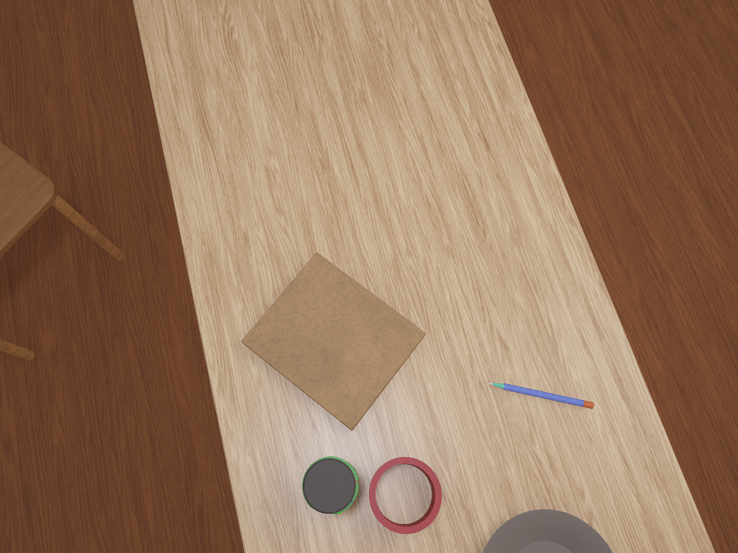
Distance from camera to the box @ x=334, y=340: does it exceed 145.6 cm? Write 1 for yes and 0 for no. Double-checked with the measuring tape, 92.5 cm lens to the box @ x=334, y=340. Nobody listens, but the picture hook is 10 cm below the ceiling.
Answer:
0
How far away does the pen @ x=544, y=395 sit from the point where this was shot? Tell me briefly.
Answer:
Relative to the camera, the pen @ x=544, y=395 sits at a depth of 91.4 cm.
